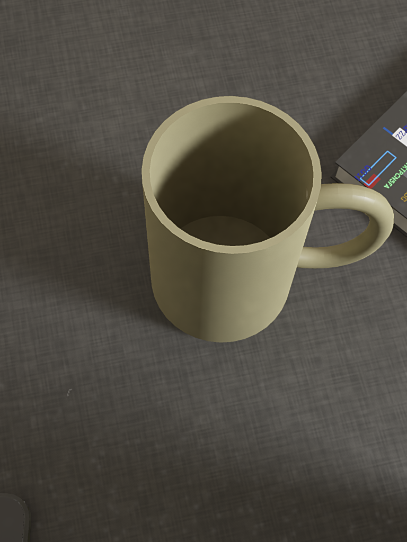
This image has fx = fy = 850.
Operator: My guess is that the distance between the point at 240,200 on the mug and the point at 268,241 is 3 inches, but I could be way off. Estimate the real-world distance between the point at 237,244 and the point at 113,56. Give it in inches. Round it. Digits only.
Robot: 5
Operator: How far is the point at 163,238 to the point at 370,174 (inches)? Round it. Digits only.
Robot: 6
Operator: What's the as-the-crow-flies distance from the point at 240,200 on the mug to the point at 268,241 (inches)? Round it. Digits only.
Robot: 4
